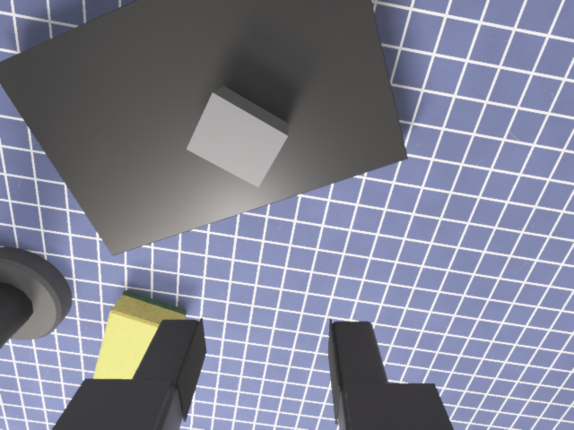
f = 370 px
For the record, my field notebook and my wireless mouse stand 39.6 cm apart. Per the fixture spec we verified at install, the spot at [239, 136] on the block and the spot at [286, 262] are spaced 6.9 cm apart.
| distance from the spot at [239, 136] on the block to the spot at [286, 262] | 6.9 cm |
